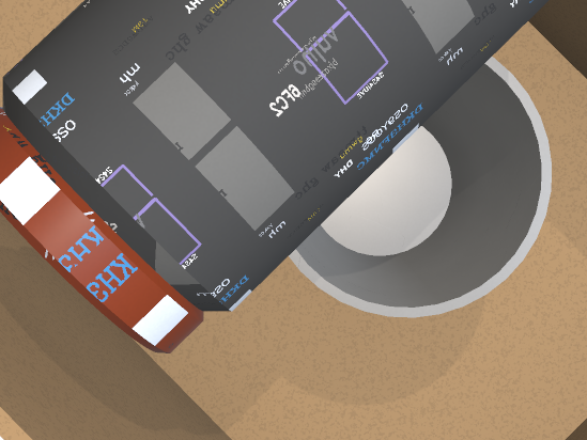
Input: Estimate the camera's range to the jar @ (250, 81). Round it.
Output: roughly 9 inches
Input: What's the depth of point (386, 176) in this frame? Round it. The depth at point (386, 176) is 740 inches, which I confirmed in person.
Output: That 740 inches doesn't fit this picture. I'd estimate 15 inches.
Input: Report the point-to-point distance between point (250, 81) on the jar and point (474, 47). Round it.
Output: roughly 2 inches
